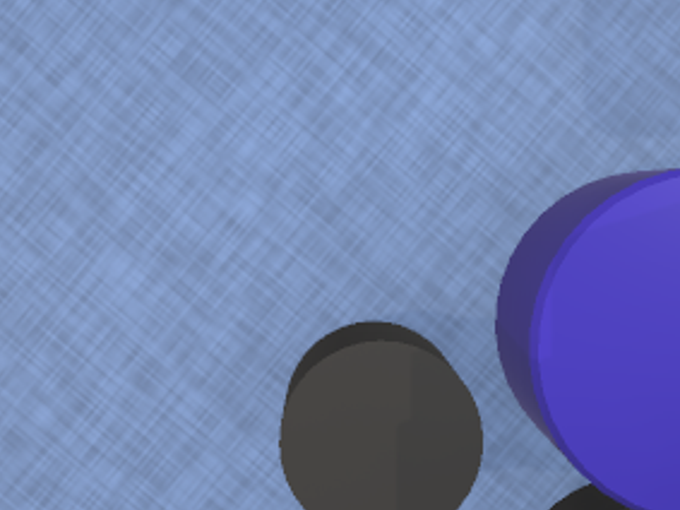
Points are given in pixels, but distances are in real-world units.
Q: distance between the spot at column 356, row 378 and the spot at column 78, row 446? 6.6 cm.
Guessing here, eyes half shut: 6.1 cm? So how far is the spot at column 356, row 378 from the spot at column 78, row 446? 6.6 cm.
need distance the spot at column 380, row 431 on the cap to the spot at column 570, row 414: 3.4 cm.
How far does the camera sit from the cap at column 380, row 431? 14 cm.
